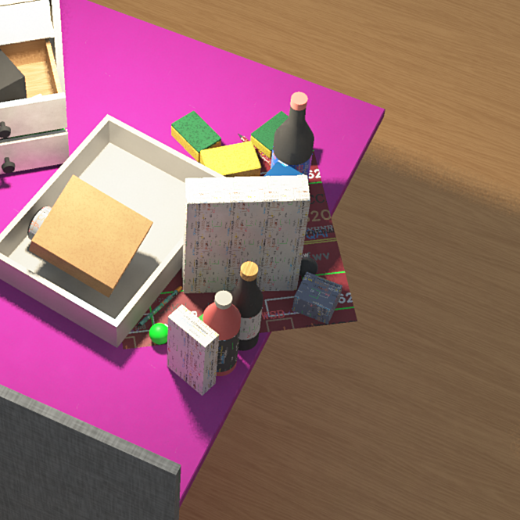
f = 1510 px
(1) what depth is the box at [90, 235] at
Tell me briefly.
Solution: Around 2.79 m.
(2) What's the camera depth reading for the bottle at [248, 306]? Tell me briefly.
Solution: Close to 2.68 m.
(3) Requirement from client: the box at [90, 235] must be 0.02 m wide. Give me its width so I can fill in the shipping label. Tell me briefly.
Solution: Something like 0.18 m.
